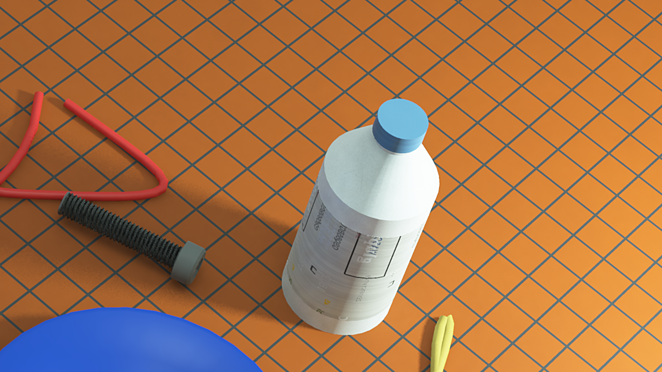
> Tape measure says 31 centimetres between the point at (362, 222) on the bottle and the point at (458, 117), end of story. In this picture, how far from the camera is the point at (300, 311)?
227 centimetres
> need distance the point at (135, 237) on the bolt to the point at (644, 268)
44 centimetres
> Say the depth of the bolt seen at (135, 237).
226 centimetres
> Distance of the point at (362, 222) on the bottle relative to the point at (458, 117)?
31 centimetres
